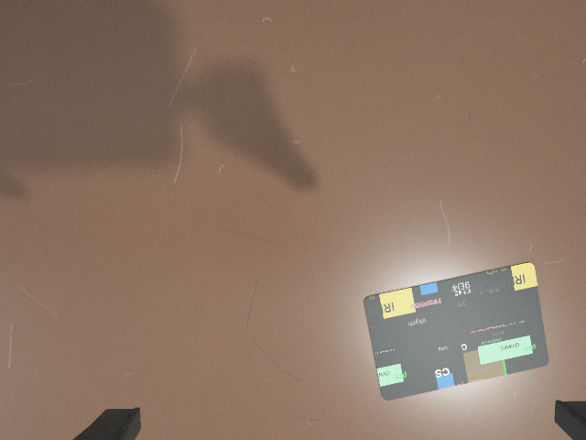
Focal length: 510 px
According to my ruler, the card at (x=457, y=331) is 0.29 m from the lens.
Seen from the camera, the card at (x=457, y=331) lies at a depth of 0.29 m.
